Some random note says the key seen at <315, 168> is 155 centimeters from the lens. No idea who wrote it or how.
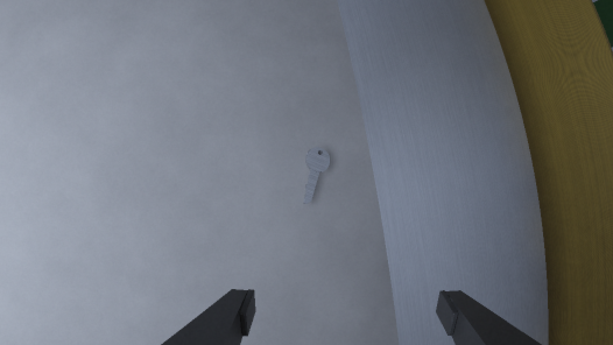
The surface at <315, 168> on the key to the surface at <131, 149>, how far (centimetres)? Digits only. 13
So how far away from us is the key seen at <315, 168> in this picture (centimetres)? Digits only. 26
